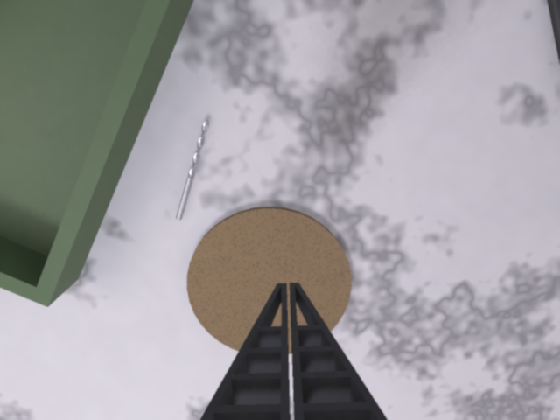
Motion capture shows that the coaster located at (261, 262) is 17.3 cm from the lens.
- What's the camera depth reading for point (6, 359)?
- 19 cm
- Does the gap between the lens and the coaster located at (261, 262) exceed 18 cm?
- no
